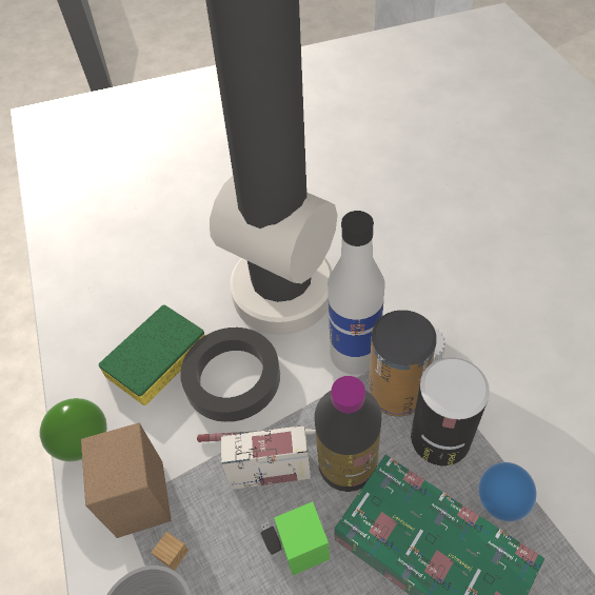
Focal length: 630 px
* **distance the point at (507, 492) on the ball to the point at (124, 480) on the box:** 14 in.
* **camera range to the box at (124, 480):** 22.2 in.
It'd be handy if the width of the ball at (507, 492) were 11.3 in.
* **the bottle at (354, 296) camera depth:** 24.9 in.
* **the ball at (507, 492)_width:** 2.1 in.
